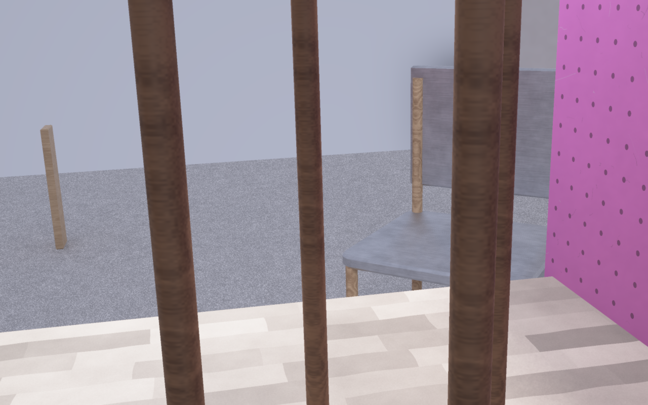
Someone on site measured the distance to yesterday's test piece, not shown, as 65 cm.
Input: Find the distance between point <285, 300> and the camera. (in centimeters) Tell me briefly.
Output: 260.5 cm, roughly.
